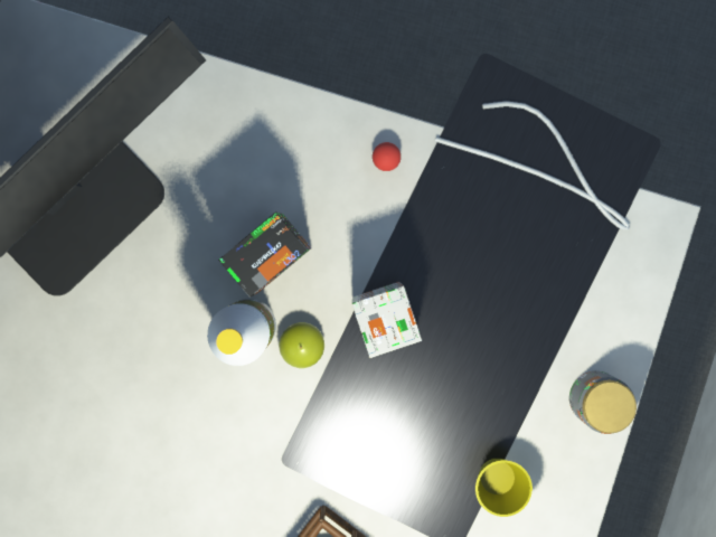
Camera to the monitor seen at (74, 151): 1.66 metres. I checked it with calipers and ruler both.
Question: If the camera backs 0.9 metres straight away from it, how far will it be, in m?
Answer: 2.56 metres

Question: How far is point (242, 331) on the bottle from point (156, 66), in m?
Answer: Approximately 0.33 metres

